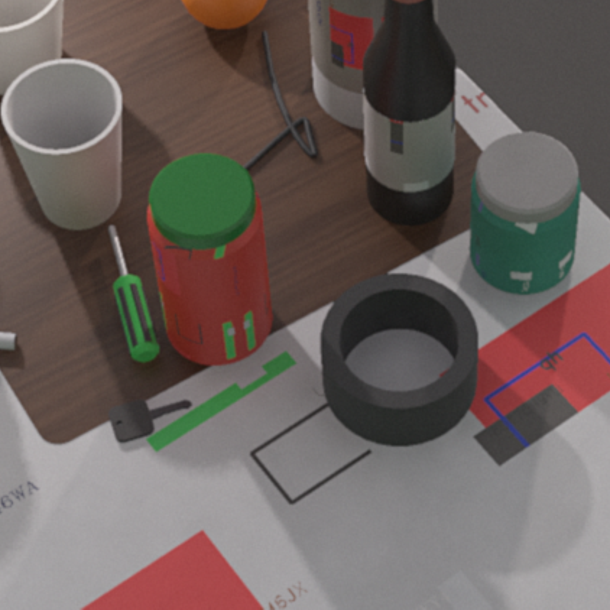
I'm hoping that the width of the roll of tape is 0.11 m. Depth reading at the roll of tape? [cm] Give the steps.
Physical size ≈ 9.8 cm
Endpoints: (321, 359), (477, 359)
Apparent size = 477 - 321 = 156 px
Focal length ≈ 2220 px
Distance = focal length · physical size / apparent size = 2220 · 9.8 / 156 = 139.5 cm
